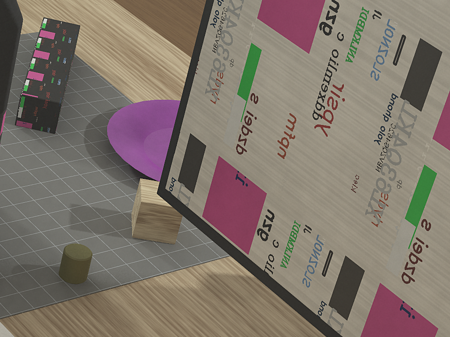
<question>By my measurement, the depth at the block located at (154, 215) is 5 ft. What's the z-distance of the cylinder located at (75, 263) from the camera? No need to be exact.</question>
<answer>Approximately 5 ft</answer>
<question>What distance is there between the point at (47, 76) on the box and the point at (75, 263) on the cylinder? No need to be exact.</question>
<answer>Approximately 1 ft</answer>
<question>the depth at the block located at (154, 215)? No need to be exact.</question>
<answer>5 ft</answer>
